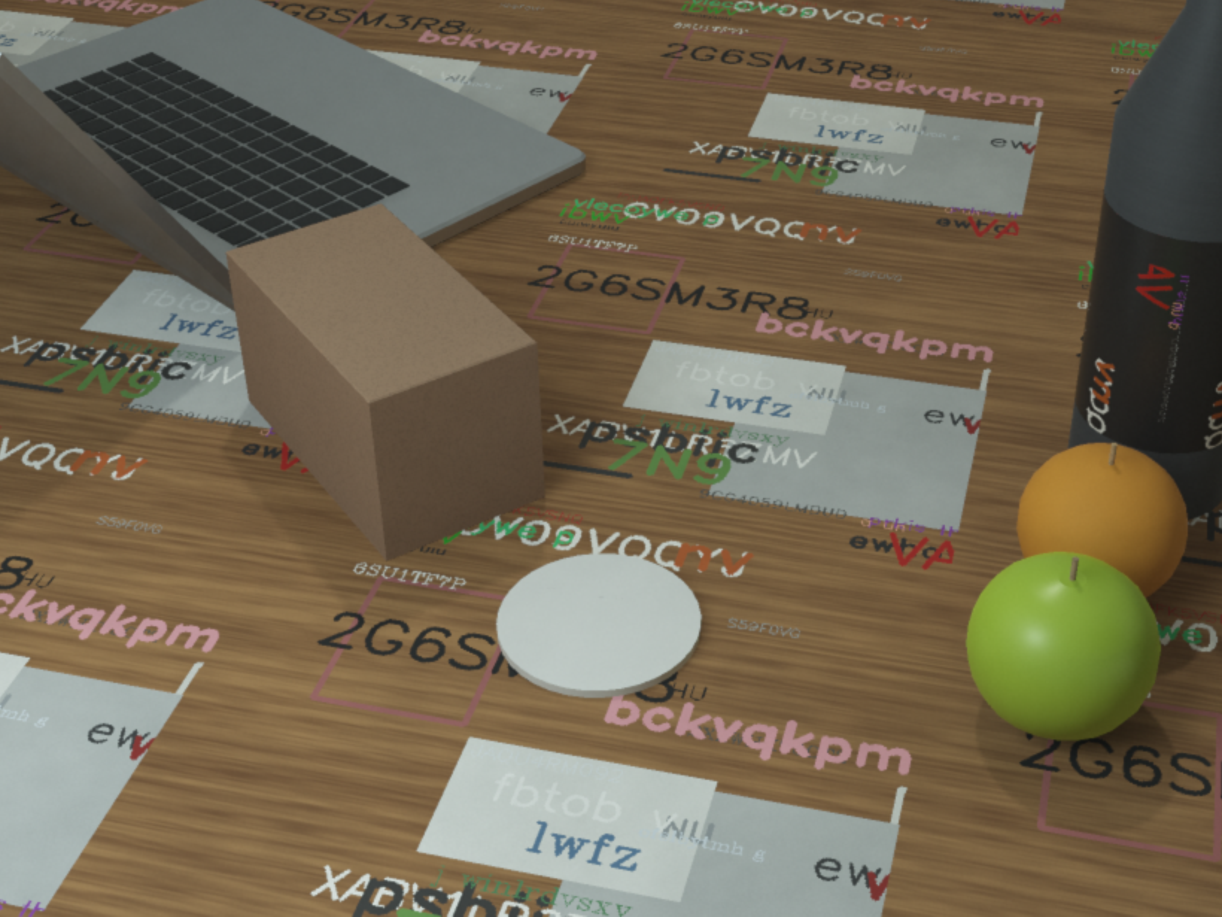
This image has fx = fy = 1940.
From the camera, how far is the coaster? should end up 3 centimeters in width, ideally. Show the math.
True size ≈ 8.7 cm
Opposite edges: (496, 625), (699, 625)
Size in pixels = 699 − 496 = 203 px
Distance = focal length × true size ÷ size in pixels = 1940 × 8.7 ÷ 203 = 83.1 cm
